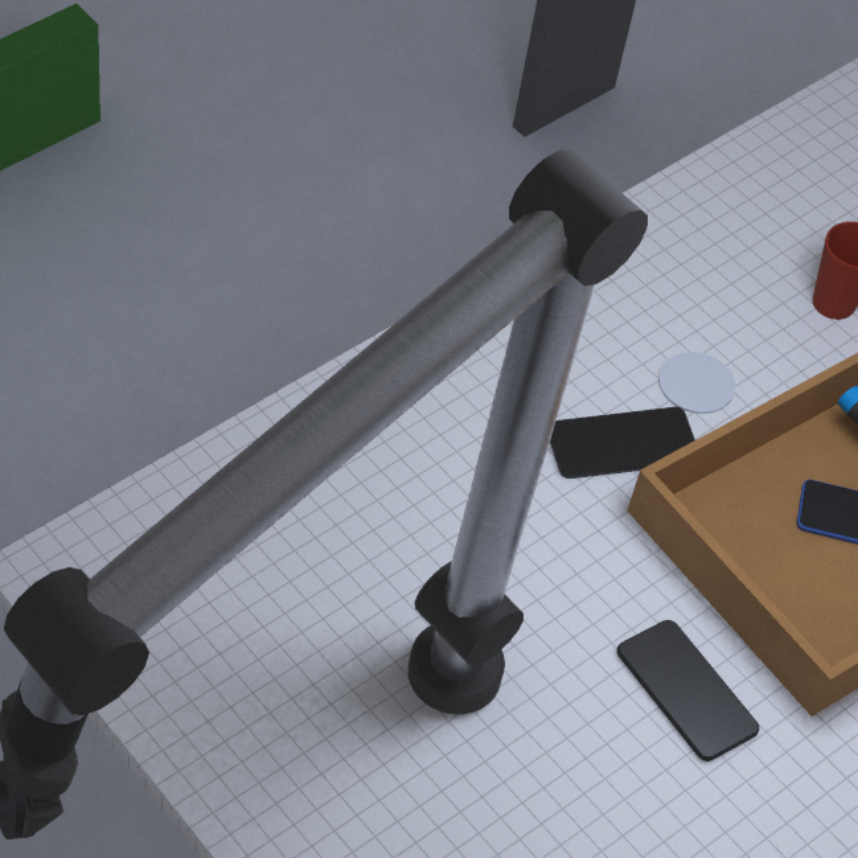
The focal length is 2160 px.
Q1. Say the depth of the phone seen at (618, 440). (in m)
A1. 2.39 m

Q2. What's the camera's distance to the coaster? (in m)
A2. 2.45 m

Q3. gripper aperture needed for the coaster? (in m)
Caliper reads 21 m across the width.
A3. 21 m can't be right. It looks like about 0.09 m.

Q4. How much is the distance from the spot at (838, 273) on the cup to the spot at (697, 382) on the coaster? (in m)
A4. 0.2 m

